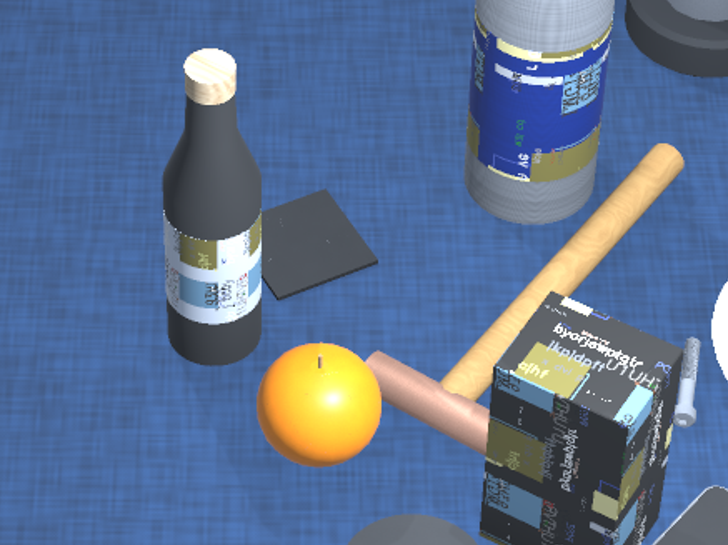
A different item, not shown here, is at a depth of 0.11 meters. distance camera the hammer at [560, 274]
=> About 1.95 meters
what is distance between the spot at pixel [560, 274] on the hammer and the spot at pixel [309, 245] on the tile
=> About 0.17 meters
